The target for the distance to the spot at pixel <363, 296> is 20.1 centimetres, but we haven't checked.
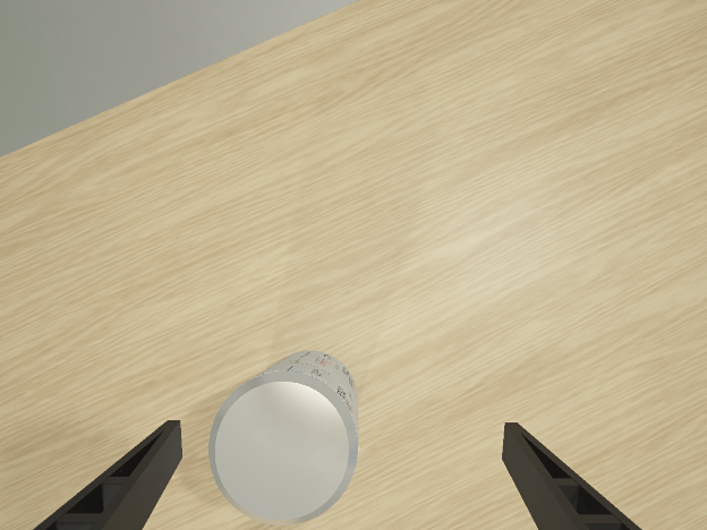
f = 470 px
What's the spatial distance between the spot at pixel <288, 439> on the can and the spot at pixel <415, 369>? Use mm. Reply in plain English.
Straight-line distance, the spot at pixel <288, 439> on the can to the spot at pixel <415, 369>: 142 mm.
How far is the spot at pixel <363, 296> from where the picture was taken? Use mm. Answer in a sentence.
The camera sees the spot at pixel <363, 296> at a depth of 331 mm.
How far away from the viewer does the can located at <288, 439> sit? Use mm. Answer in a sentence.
In camera coordinates, the can located at <288, 439> has a depth of 203 mm.
